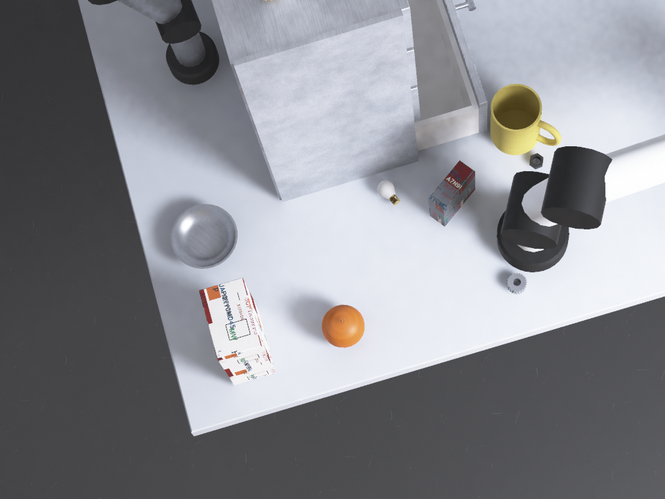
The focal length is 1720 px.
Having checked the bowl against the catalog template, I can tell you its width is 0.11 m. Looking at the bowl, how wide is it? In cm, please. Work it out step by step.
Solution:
Physical size ~ 11.0 cm, as given
There's nothing to calculate: the width is 11.0 cm.
